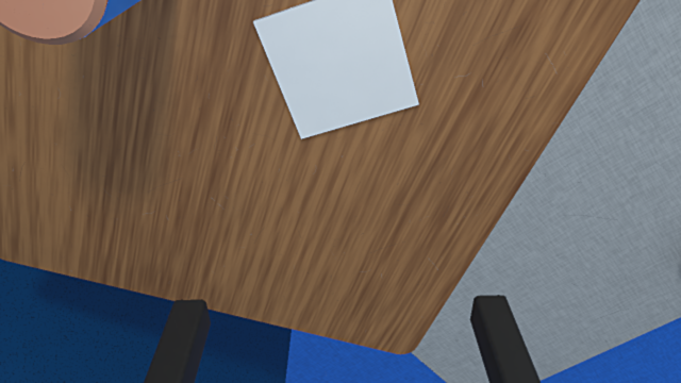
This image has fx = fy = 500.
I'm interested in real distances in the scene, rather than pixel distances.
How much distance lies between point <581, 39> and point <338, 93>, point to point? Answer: approx. 6.9 inches
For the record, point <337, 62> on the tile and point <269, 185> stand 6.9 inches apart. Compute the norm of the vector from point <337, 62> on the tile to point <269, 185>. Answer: 6.9 inches
